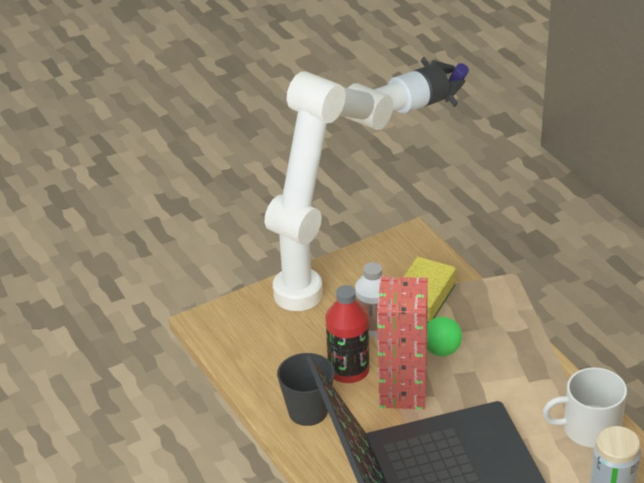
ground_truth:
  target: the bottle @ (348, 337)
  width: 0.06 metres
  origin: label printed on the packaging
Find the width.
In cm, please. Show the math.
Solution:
Physical size: about 6.0 cm (your figure)
No estimate is needed, so the answer is 6.0 cm.
